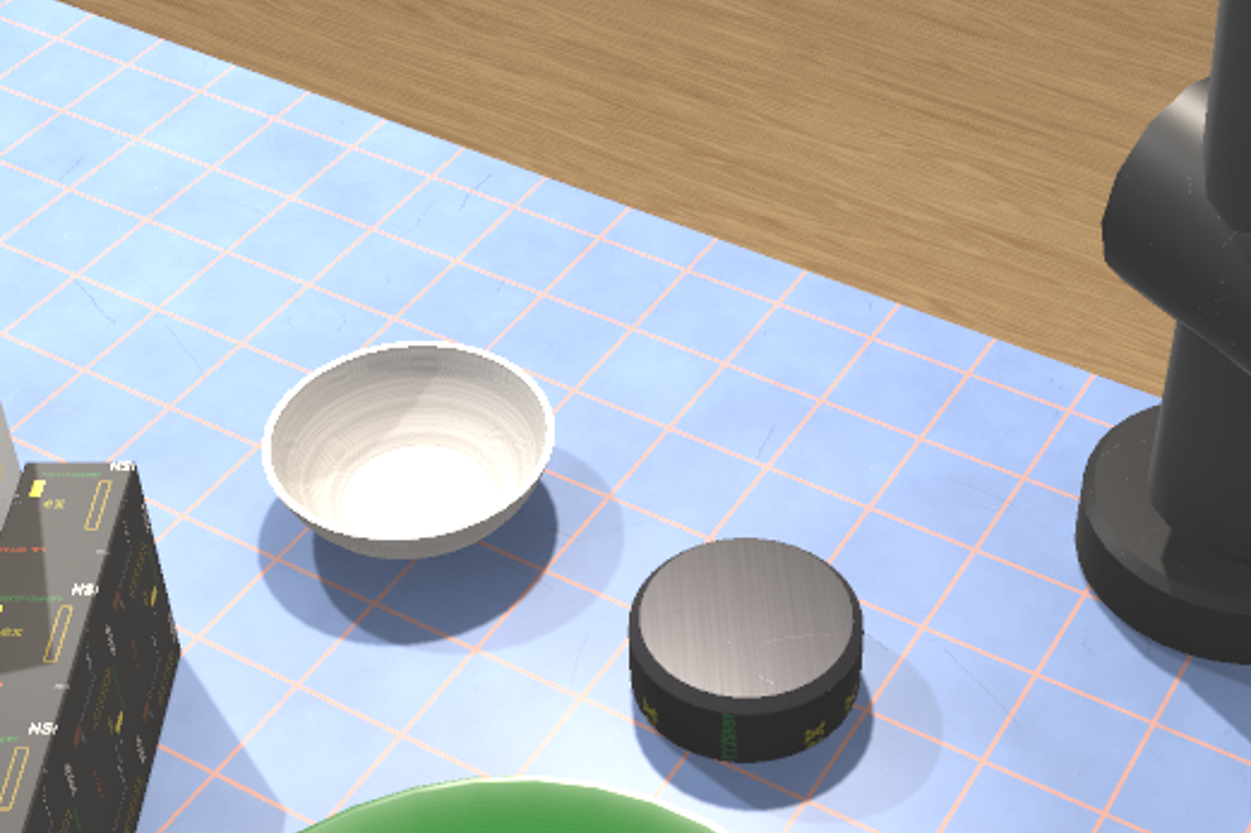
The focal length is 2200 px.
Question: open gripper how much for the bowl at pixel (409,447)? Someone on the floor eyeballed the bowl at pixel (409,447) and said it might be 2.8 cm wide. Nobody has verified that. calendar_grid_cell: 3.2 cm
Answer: 11.1 cm

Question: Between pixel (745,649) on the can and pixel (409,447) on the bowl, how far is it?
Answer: 19.5 cm

